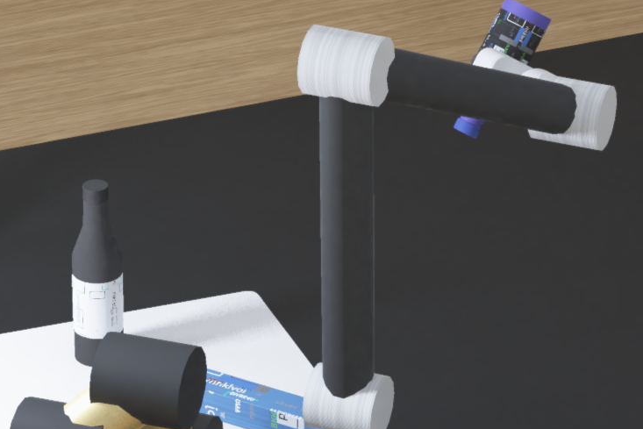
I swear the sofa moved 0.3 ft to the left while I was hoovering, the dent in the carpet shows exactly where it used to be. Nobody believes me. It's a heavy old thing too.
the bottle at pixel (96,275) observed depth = 13 ft
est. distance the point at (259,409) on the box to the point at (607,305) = 1.7 ft
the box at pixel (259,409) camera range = 12.7 ft
